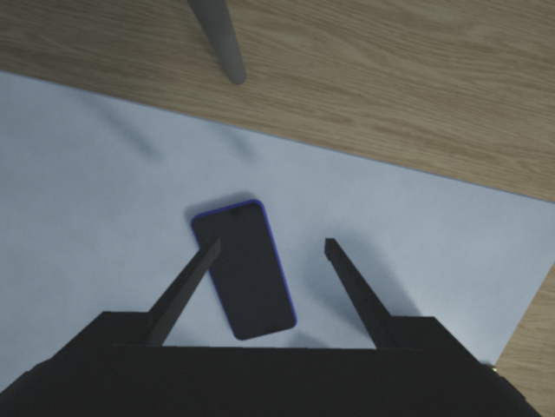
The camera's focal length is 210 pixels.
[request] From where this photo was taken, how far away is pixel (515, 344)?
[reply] About 1.458 m.
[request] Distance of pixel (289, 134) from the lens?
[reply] About 1.079 m.
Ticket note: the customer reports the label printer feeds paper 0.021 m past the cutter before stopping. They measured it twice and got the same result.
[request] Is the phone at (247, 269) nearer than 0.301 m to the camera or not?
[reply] Yep.
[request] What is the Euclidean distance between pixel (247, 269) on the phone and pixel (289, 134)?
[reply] About 0.972 m.
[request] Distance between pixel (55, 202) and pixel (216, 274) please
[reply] About 0.168 m.
